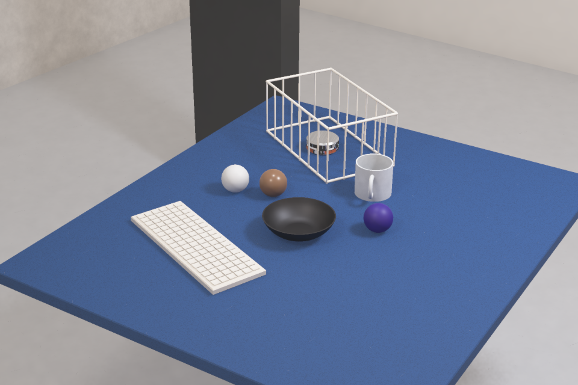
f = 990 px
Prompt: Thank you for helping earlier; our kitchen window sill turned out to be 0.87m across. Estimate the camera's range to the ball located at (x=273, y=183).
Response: Approximately 2.32m.

